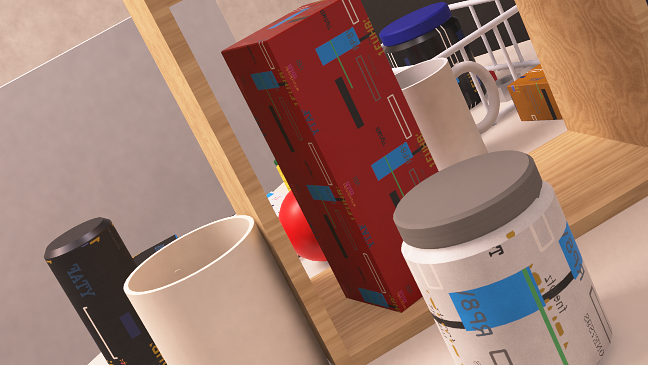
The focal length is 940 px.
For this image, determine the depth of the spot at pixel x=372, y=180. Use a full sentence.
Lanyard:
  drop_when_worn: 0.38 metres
Seen from the camera, the spot at pixel x=372, y=180 lies at a depth of 0.595 metres.
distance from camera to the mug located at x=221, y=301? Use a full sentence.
The camera sees the mug located at x=221, y=301 at a depth of 0.547 metres.
